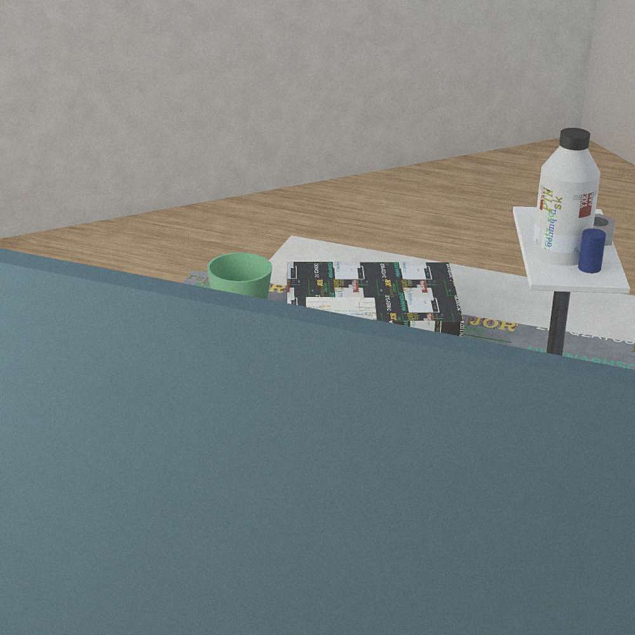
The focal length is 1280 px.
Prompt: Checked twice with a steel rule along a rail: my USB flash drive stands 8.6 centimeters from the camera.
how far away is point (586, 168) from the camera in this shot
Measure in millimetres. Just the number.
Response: 1297

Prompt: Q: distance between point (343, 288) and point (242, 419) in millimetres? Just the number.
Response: 753

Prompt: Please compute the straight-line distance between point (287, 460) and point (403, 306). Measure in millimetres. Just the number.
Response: 720

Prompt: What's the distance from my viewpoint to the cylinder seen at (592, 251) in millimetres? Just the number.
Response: 1313

